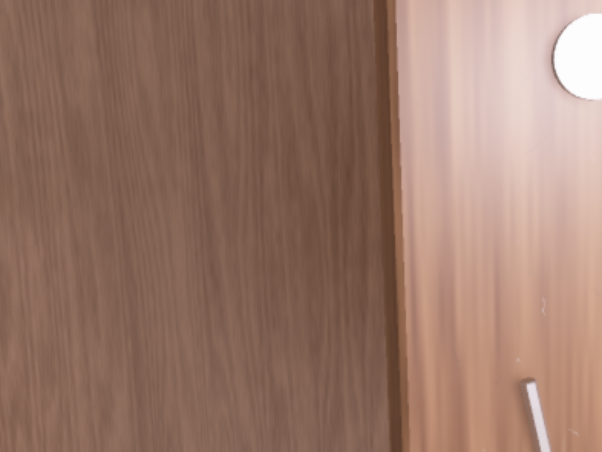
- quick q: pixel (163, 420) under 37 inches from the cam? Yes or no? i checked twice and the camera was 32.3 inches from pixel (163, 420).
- Yes
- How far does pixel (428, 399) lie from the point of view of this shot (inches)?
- 6.1 inches
